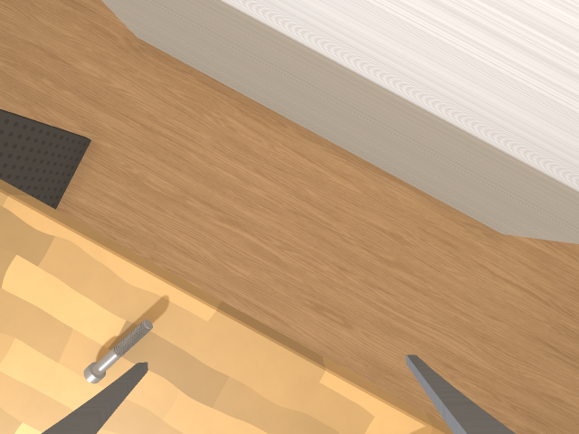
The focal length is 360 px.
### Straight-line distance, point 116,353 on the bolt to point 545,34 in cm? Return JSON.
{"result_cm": 45.9}

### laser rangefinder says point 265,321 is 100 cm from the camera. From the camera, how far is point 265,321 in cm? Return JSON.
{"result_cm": 100}

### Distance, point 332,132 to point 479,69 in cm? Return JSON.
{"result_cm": 53.9}

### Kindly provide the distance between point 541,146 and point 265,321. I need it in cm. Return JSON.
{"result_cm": 78}

